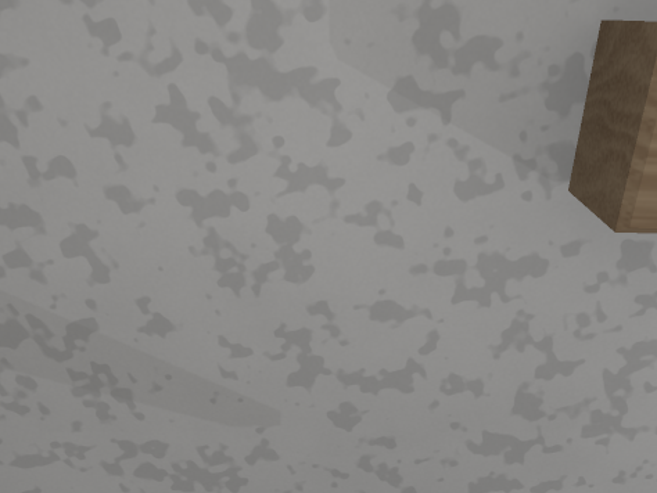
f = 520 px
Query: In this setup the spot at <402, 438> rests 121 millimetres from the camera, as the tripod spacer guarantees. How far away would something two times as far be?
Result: 242 millimetres
